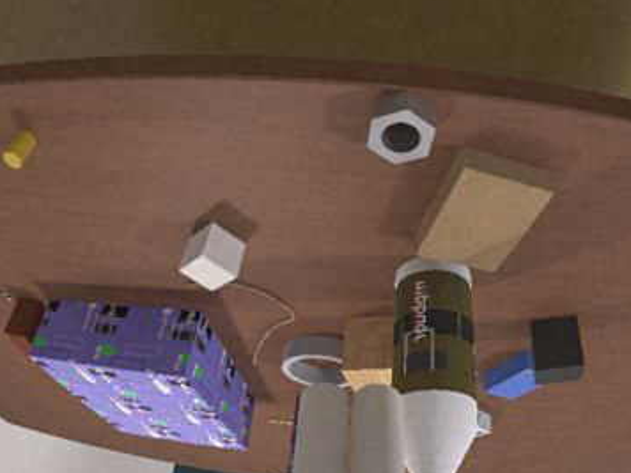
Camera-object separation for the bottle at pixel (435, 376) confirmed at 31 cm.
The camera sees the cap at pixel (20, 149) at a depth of 31 cm.
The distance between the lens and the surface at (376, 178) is 32 cm.
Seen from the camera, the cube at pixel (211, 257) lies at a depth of 36 cm.
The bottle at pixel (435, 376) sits 31 cm from the camera.
